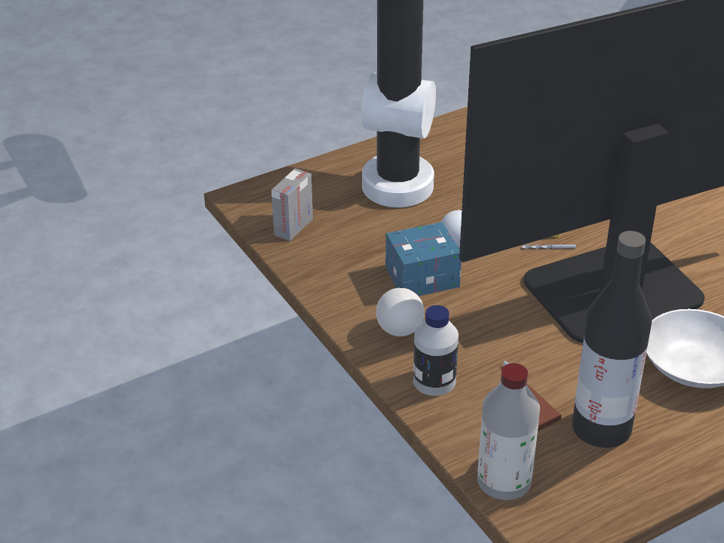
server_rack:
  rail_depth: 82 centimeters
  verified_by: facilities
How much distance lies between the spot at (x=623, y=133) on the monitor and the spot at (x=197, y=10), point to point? Somewhere around 261 centimeters.
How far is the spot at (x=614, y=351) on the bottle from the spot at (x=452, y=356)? Roughly 23 centimeters in a straight line.
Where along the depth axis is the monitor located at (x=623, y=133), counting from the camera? Roughly 164 centimeters from the viewpoint.
